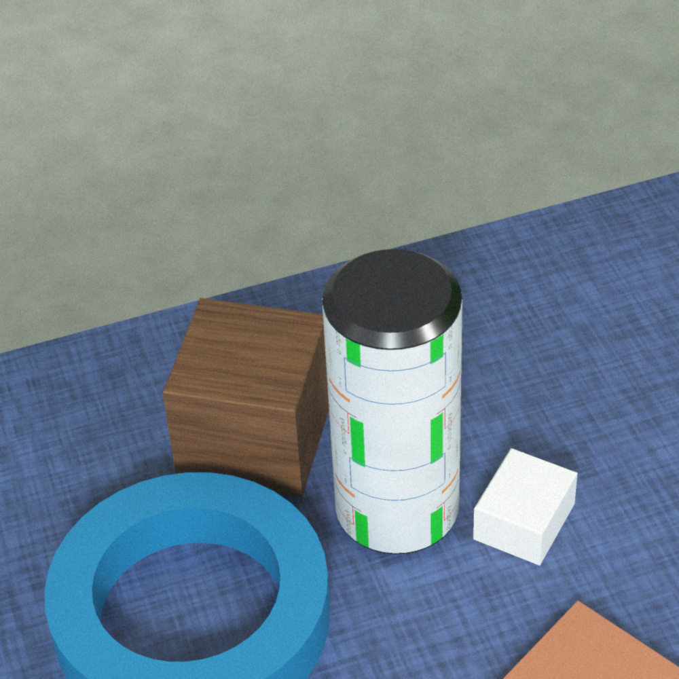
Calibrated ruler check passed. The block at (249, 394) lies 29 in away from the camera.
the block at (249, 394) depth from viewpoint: 29 in
